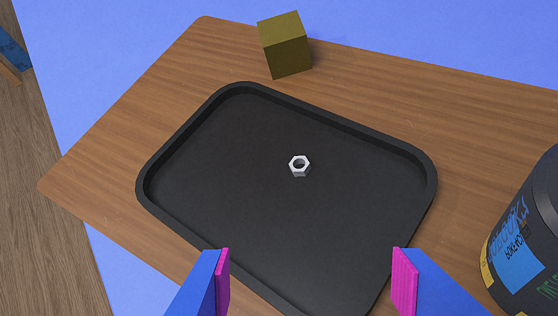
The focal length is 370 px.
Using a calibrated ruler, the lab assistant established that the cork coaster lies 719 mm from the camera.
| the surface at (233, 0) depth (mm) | 501 |
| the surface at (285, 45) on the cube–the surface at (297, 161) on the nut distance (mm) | 122 |
